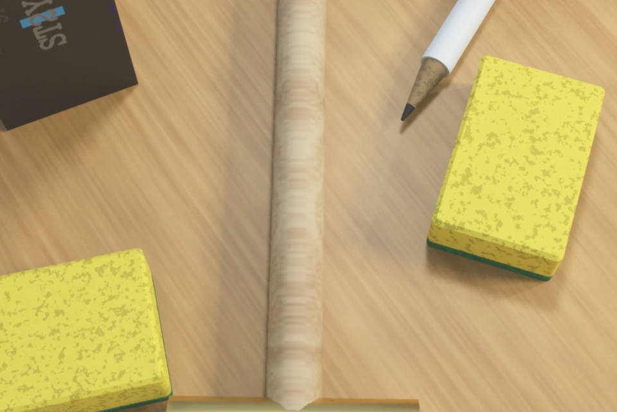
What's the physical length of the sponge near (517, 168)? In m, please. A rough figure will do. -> 0.1 m
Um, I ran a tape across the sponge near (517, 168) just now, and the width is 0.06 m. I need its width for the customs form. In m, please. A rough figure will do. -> 0.06 m
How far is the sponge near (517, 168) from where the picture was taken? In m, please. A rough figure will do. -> 0.51 m
